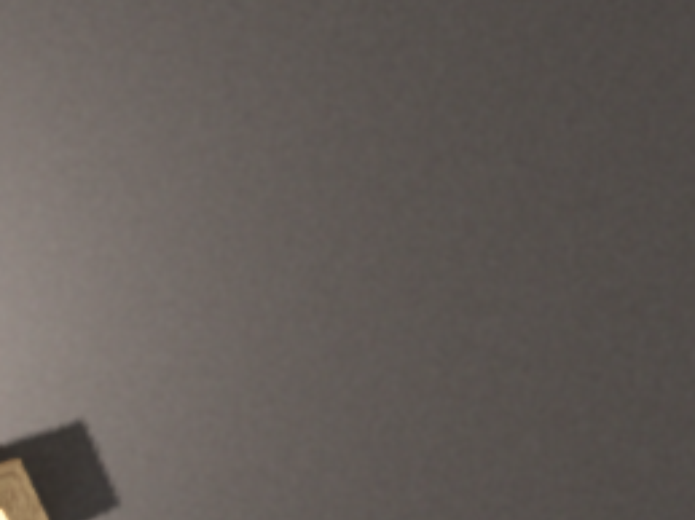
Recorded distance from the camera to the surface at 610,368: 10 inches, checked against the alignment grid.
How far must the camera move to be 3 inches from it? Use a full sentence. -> That comes to 7 inches.
